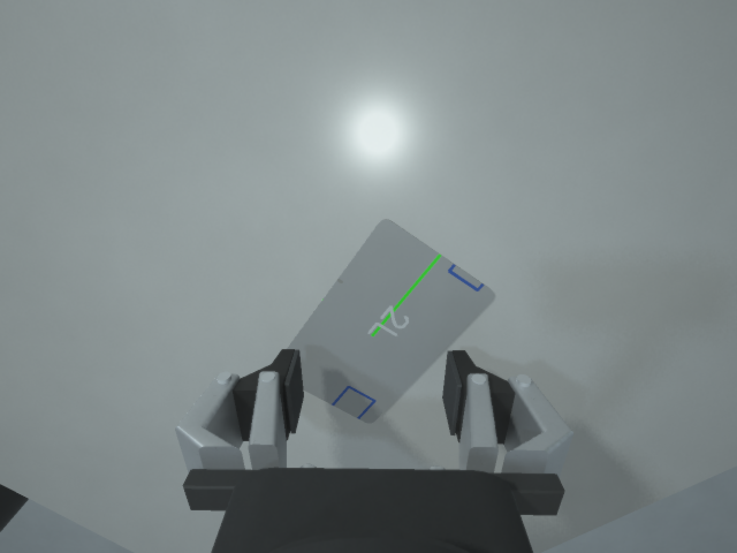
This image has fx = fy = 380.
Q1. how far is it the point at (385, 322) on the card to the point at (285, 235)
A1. 5.2 centimetres

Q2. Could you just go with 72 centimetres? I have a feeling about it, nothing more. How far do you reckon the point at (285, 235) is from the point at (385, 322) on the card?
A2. 5.2 centimetres

